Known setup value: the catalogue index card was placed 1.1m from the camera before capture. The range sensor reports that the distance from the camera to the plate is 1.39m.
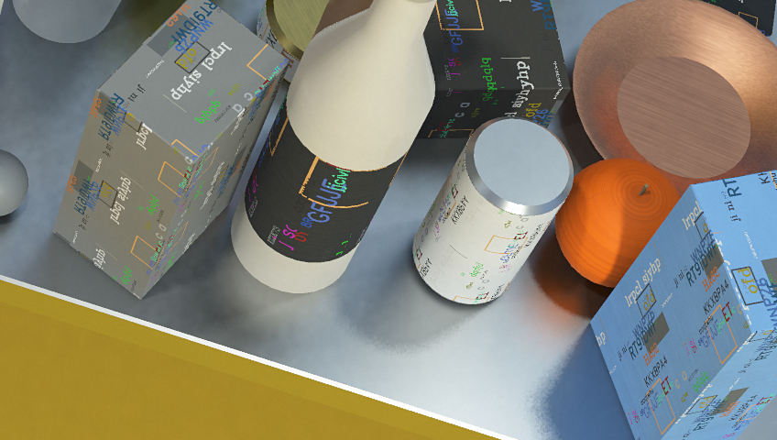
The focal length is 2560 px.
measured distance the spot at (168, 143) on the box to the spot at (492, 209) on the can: 0.17m
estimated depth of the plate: 1.39m
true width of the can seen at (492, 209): 0.05m
